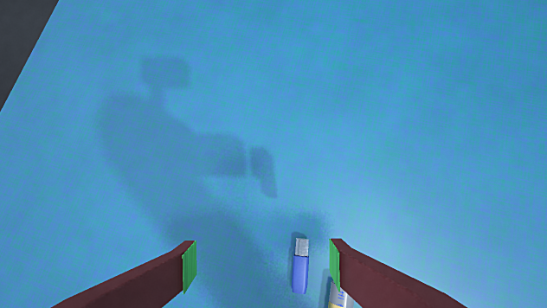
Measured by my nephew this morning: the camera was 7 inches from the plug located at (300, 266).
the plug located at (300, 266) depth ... 7 inches.
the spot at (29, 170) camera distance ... 9 inches.
